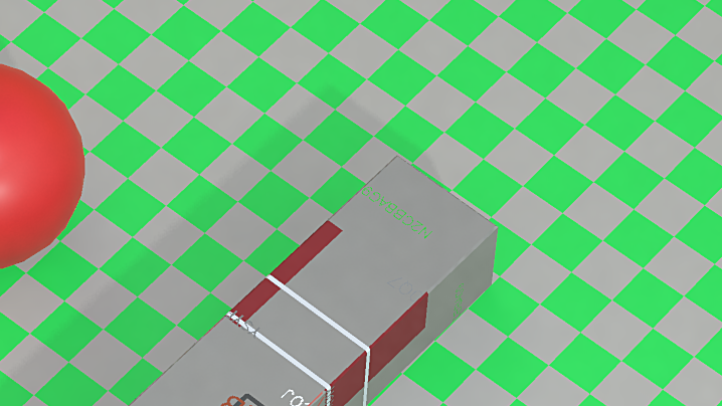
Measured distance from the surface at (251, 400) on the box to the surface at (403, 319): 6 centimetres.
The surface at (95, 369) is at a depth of 146 centimetres.
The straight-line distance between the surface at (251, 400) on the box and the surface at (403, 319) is 6 centimetres.
